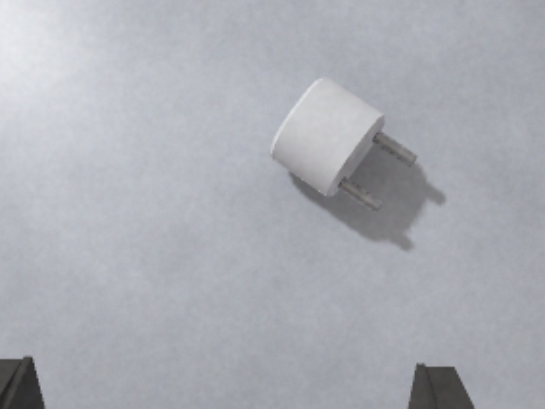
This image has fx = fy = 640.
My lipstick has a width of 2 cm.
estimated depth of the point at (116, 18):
24 cm
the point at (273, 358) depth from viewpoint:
20 cm
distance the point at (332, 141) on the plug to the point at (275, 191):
3 cm
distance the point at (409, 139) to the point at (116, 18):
11 cm
